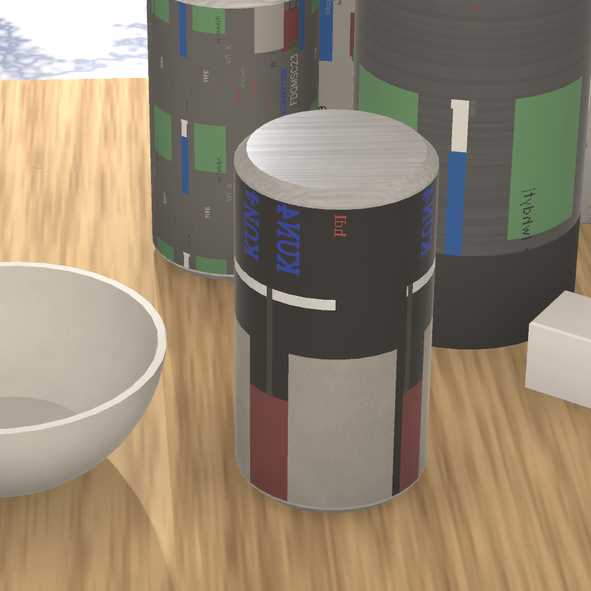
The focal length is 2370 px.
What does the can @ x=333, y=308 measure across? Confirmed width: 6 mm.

It looks closer to 6 cm, so I'd double-check that 6 mm.

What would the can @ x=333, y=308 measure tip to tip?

That's around 13 cm.

